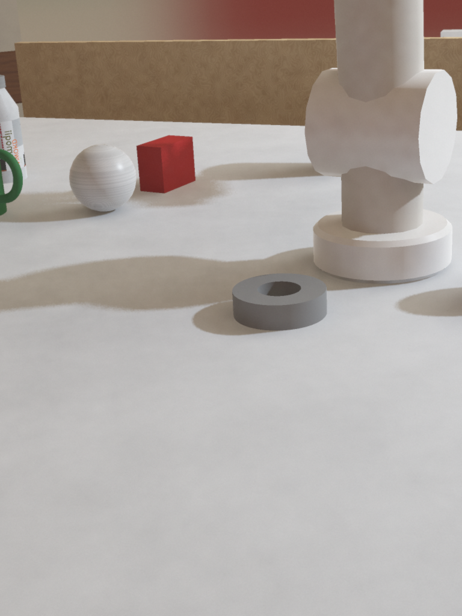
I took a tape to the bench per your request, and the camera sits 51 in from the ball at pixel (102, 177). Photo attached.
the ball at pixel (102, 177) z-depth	51 in
